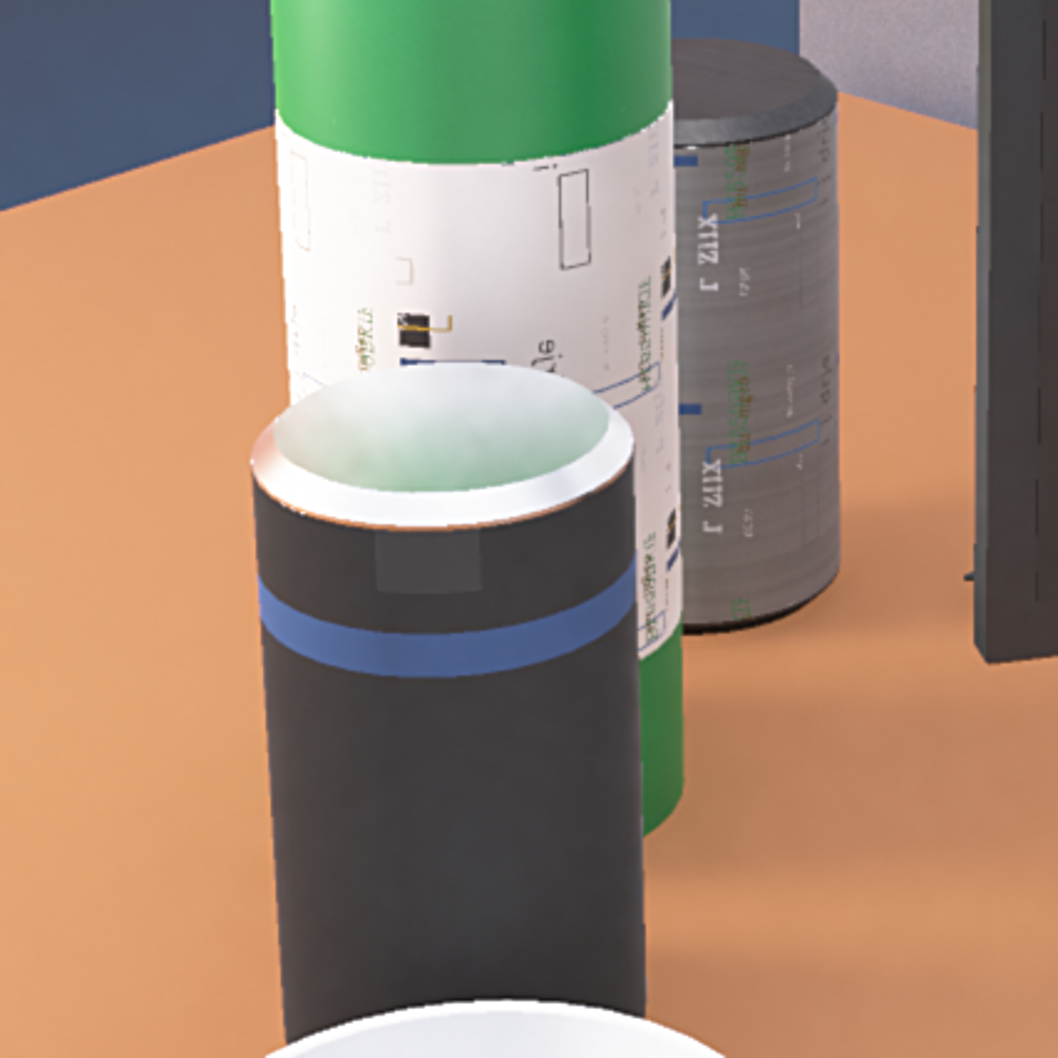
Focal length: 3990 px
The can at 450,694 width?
6.4 centimeters
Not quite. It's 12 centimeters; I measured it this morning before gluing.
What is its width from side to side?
12 centimeters
